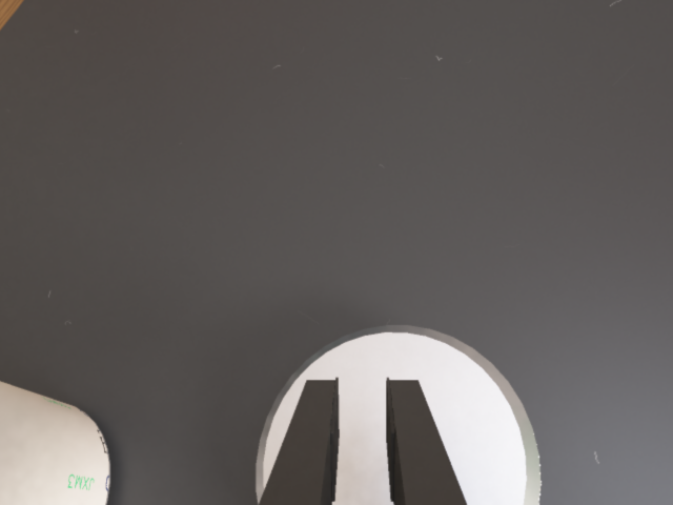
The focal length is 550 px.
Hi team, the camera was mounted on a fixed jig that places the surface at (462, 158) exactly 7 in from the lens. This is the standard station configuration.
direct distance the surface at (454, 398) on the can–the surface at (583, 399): 1.6 in
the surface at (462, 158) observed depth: 7 in
